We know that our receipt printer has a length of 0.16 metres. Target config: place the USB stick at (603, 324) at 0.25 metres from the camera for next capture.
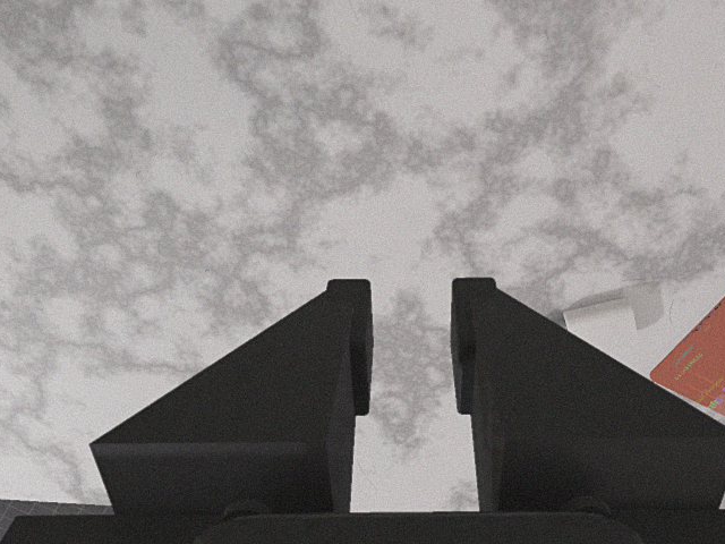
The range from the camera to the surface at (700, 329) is 0.21 metres.
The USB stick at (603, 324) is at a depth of 0.21 metres.
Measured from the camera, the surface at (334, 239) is 0.21 metres away.
